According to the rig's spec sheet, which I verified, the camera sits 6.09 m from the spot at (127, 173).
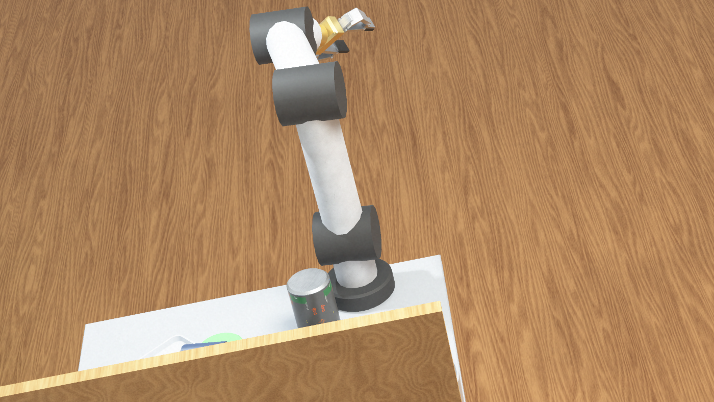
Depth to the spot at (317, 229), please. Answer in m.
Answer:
3.28 m
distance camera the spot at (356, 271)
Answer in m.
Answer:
3.32 m
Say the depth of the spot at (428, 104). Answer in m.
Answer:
6.07 m
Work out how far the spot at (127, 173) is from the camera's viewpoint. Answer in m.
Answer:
6.09 m
